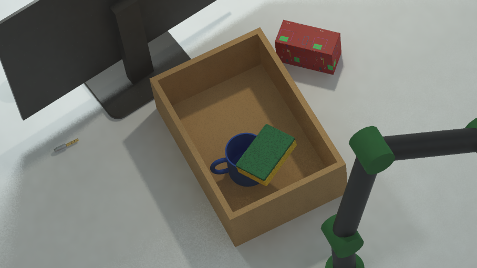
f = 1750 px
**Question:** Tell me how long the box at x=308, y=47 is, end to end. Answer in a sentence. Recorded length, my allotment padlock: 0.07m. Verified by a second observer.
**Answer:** The overall length of the box at x=308, y=47 works out to 0.14m.

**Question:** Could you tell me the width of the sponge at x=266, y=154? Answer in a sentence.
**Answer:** The true width of the sponge at x=266, y=154 is 0.08m.

